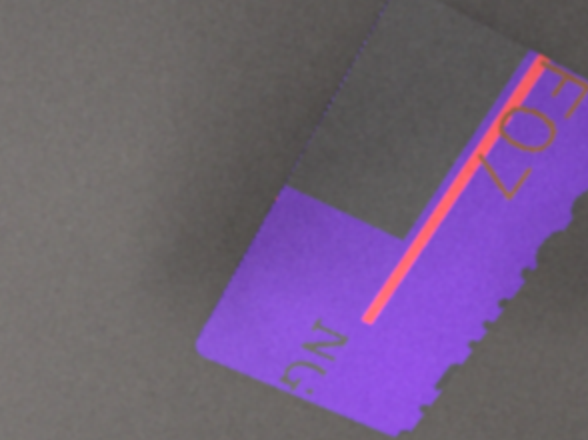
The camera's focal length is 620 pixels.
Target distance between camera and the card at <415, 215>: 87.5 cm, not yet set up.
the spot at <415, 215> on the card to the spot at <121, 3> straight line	6.9 cm
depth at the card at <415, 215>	12.8 cm
